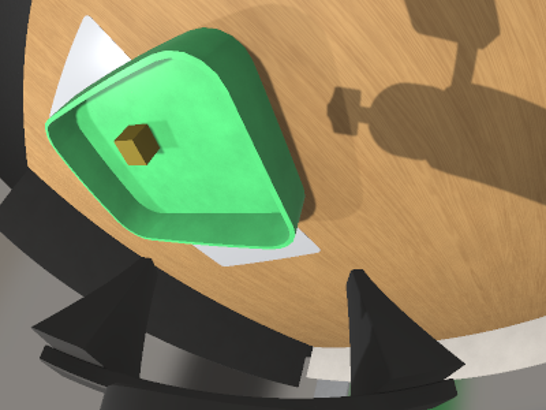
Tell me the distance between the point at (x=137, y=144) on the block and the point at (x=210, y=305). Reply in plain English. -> Straight-line distance, the point at (x=137, y=144) on the block to the point at (x=210, y=305): 677 millimeters.
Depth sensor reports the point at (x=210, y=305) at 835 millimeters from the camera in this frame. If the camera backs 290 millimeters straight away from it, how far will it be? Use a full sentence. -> That comes to 1125 millimeters.
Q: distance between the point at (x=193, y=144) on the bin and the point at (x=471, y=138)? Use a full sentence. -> The direct distance between the point at (x=193, y=144) on the bin and the point at (x=471, y=138) works out to 286 millimeters.
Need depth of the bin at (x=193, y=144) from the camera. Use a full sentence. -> The bin at (x=193, y=144) sits 299 millimeters from the camera.
